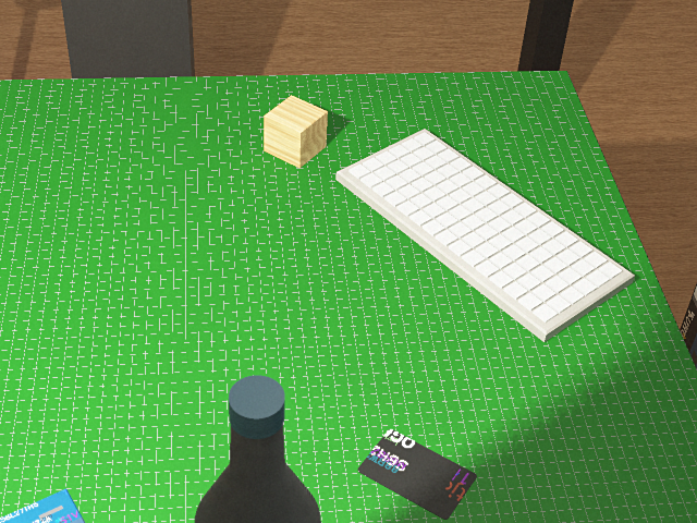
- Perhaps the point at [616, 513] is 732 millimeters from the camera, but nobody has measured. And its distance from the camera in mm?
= 918
